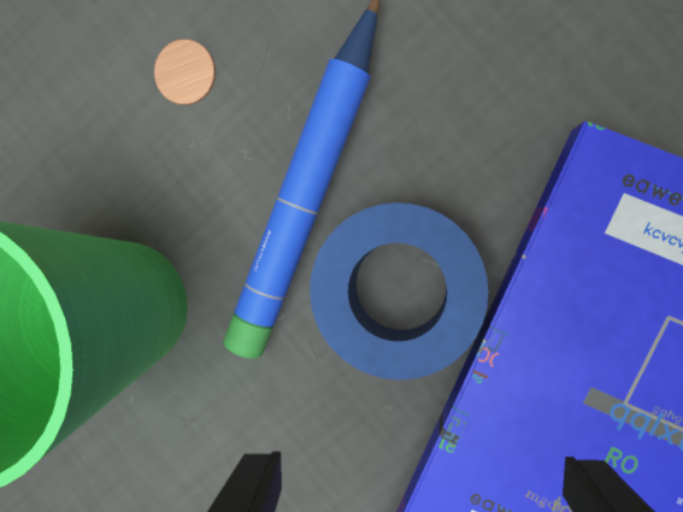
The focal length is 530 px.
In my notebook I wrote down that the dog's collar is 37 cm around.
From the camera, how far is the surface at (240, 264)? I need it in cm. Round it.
20

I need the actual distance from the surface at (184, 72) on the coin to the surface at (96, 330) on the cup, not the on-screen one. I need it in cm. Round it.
10

